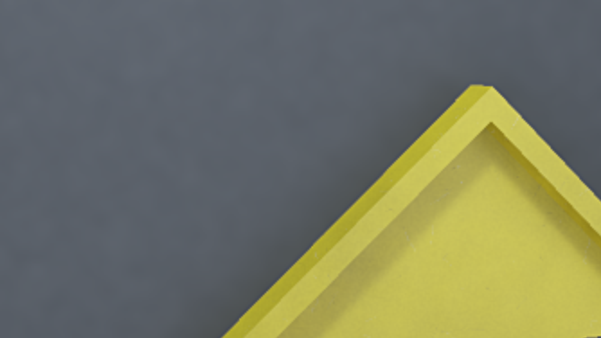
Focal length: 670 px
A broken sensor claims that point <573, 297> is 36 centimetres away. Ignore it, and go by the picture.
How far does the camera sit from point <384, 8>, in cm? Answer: 16
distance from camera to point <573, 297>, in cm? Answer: 17.6
